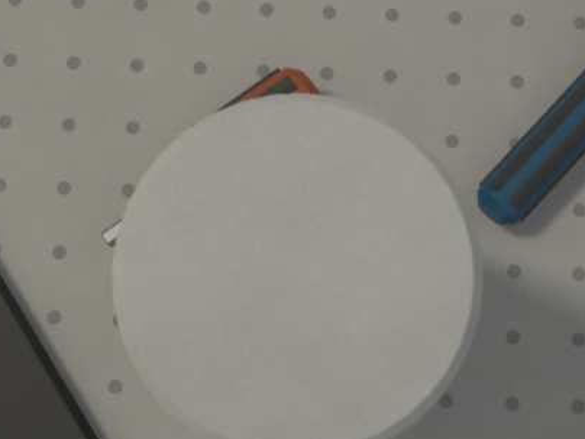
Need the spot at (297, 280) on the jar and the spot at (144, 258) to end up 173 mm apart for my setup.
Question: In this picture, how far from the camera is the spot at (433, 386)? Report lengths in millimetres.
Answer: 166

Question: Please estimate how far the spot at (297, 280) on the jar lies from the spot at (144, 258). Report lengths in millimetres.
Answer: 27

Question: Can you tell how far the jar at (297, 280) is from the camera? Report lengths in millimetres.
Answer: 168

